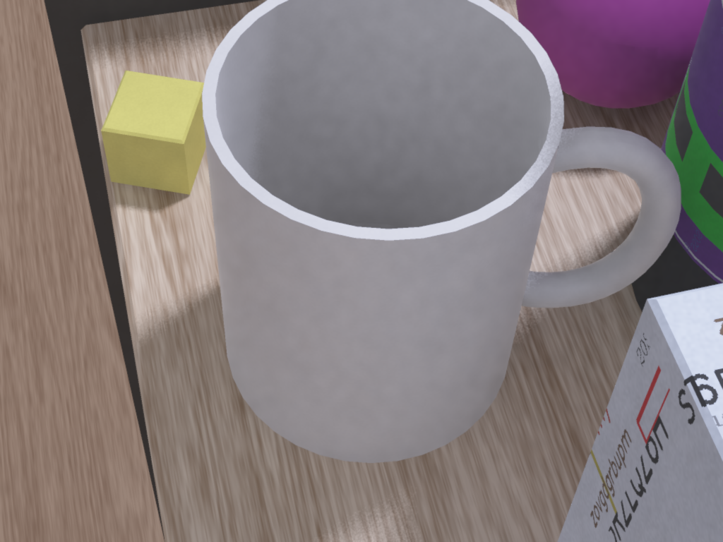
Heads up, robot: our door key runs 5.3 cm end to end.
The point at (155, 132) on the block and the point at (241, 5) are 8.8 cm apart.
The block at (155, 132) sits 39.1 cm from the camera.
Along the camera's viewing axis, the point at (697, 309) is 16.2 cm out.
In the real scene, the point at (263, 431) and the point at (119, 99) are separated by 11.3 cm, point to point.
